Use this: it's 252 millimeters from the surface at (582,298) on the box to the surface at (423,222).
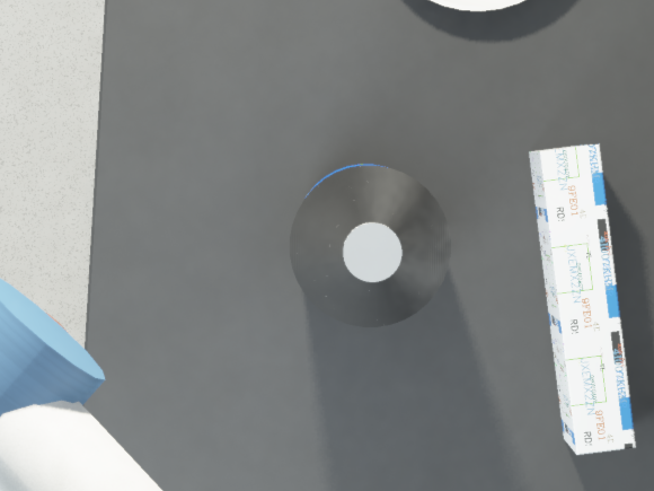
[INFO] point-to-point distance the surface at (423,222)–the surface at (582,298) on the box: 252 millimeters
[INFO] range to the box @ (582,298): 1716 millimeters
